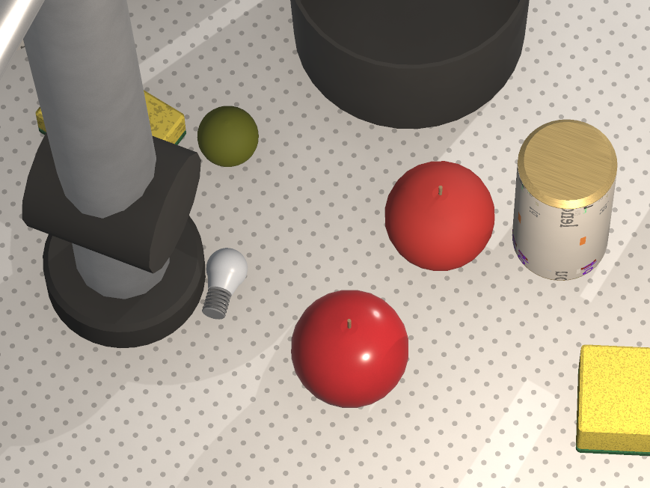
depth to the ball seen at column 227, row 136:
2.44 m
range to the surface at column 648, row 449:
2.36 m
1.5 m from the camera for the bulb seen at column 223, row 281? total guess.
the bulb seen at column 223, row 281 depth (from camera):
2.41 m
